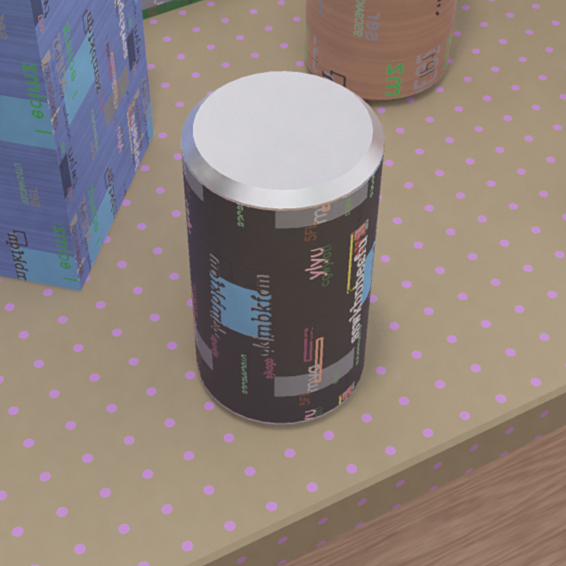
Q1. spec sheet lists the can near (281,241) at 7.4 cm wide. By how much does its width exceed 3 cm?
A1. 4.4 cm.

